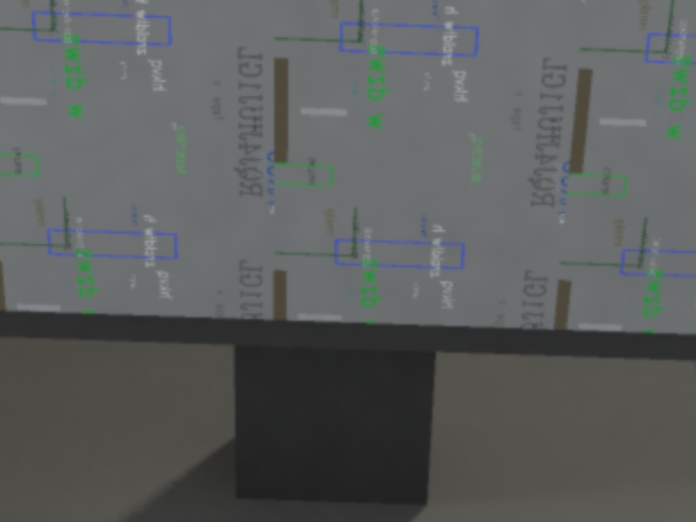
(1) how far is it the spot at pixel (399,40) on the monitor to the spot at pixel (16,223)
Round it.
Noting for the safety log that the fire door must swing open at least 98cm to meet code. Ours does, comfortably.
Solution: Around 12cm, point to point.
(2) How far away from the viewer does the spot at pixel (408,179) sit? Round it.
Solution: About 76cm.
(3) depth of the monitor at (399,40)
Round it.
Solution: The camera is 72cm from the monitor at (399,40).
